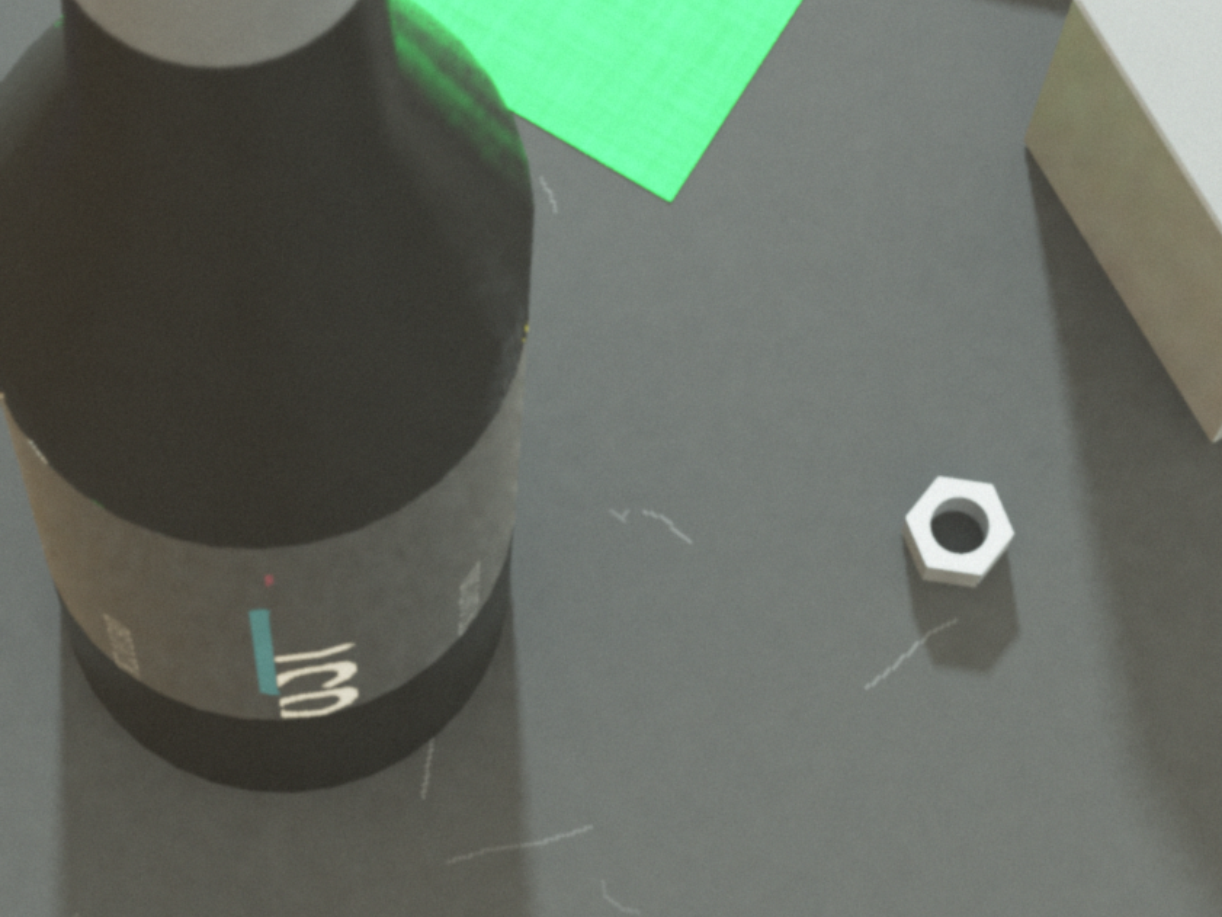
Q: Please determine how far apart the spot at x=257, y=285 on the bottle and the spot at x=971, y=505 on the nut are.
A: 18.9 cm
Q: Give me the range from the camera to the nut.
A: 60.1 cm
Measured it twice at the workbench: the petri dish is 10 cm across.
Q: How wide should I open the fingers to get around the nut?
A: 1.3 cm
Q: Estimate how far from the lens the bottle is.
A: 42.8 cm
